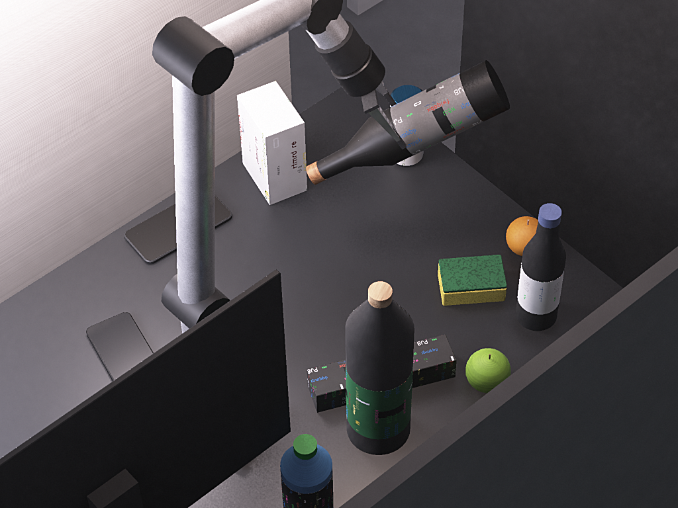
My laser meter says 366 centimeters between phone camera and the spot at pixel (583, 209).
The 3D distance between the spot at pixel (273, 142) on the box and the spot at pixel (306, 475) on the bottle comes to 72 centimeters.
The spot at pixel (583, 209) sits 366 centimeters from the camera.
